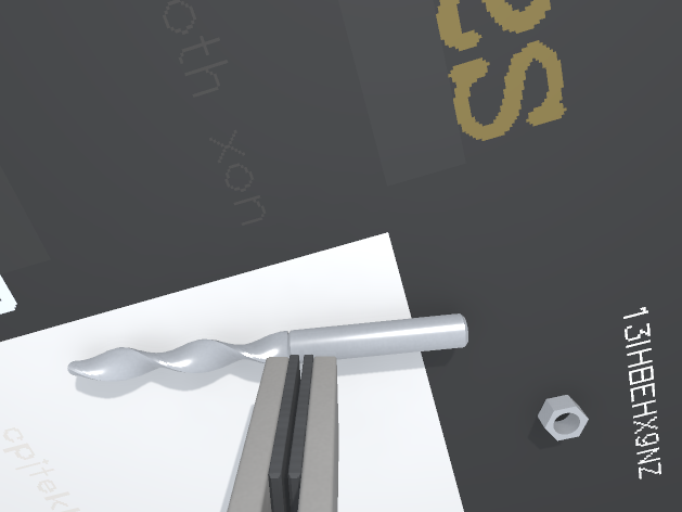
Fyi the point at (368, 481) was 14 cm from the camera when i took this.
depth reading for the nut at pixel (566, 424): 13 cm.
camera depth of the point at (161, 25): 10 cm.
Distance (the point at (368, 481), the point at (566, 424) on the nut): 6 cm.
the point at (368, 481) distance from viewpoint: 14 cm.
